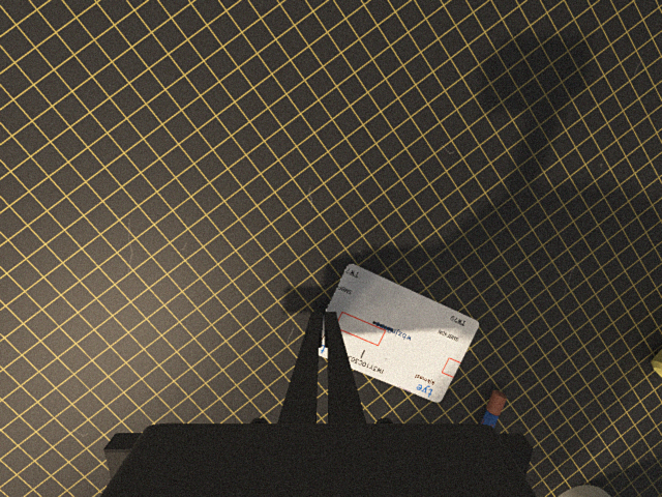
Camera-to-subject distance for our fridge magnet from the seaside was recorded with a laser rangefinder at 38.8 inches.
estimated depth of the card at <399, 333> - 6.8 inches
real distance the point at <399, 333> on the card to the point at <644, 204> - 6.5 inches
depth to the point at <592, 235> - 7 inches
